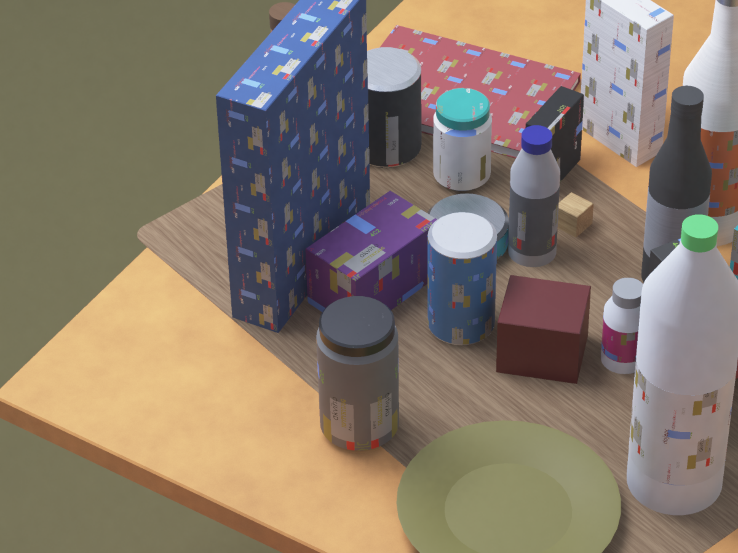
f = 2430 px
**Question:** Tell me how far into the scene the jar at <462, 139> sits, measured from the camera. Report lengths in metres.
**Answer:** 2.49 m

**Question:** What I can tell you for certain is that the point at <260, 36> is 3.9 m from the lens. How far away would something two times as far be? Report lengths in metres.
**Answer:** 7.8 m

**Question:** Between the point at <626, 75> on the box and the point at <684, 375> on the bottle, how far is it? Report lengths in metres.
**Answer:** 0.53 m

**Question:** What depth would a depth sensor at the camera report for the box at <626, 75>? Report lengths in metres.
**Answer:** 2.59 m

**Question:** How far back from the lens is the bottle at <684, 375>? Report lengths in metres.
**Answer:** 2.15 m

